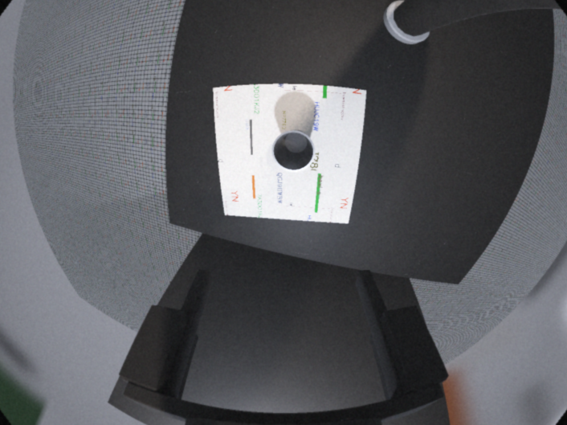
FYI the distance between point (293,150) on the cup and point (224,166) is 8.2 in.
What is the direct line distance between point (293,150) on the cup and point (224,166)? 8.2 in
